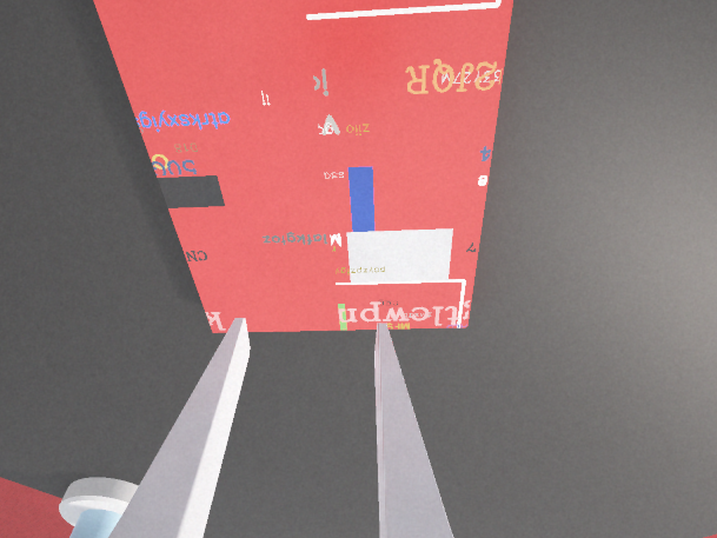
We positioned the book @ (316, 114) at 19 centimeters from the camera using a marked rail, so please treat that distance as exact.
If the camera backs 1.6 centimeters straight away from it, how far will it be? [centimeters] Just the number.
20.6
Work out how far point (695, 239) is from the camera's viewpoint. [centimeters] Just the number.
24.9
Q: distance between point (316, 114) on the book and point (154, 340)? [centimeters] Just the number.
20.6
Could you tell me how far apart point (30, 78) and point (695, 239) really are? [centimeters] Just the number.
34.4
